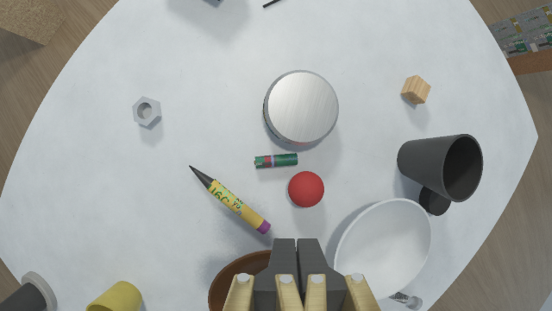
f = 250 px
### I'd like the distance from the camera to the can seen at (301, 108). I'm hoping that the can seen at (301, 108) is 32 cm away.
About 27 cm.

